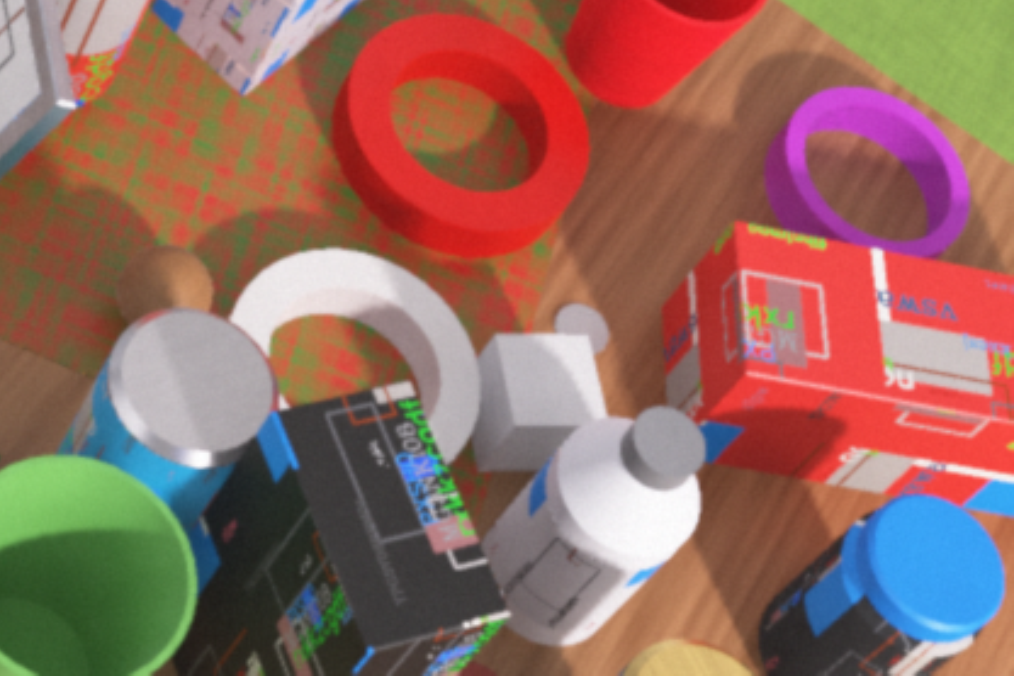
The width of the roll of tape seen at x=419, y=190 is 11.2 centimetres.
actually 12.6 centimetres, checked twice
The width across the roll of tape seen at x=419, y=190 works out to 12.6 centimetres.
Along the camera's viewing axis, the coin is 144 centimetres out.
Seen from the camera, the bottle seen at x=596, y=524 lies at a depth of 125.6 centimetres.
